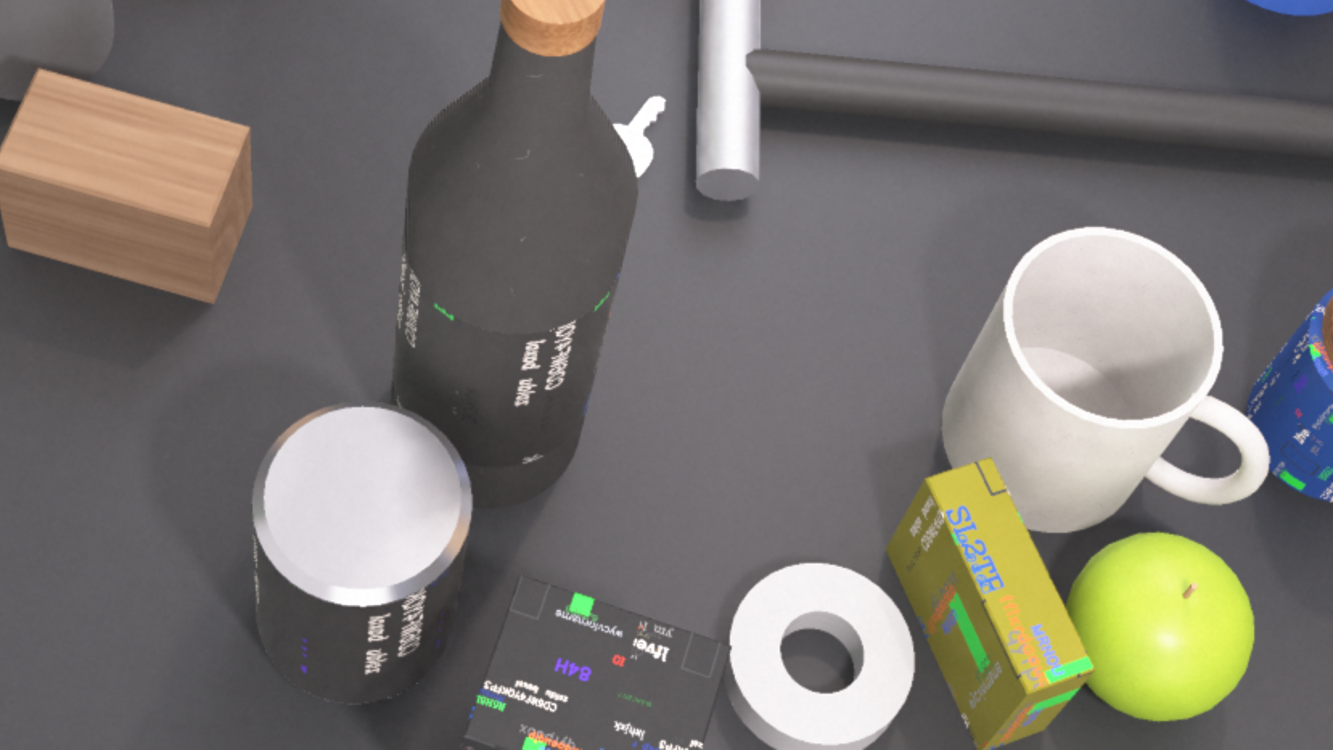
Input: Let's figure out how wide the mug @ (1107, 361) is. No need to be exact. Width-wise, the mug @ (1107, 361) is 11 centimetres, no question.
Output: No need to estimate: it's 11 centimetres.
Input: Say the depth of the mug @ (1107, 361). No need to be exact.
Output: 95 centimetres from the camera.
